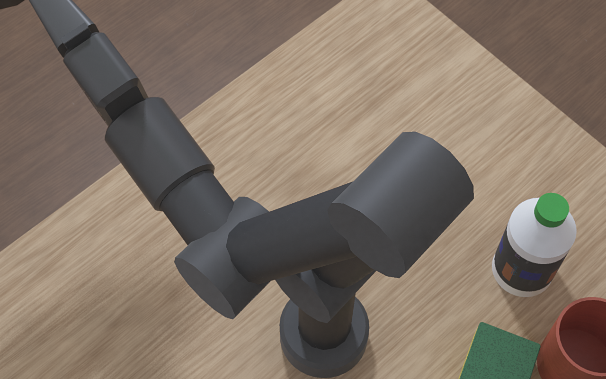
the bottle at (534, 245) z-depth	956 mm.
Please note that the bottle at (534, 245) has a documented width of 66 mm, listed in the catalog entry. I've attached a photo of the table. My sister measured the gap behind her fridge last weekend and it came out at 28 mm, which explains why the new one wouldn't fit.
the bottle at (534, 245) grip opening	66 mm.
